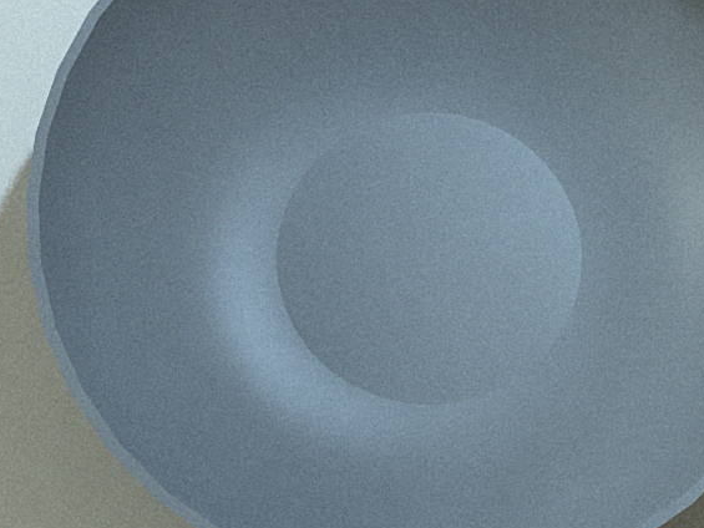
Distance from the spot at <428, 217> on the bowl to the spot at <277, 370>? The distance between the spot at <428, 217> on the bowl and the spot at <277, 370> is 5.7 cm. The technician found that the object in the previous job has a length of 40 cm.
5.7 cm
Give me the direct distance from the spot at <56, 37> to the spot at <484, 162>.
~12.1 cm
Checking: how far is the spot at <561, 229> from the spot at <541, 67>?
~4.4 cm
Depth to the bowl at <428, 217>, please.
~70.3 cm
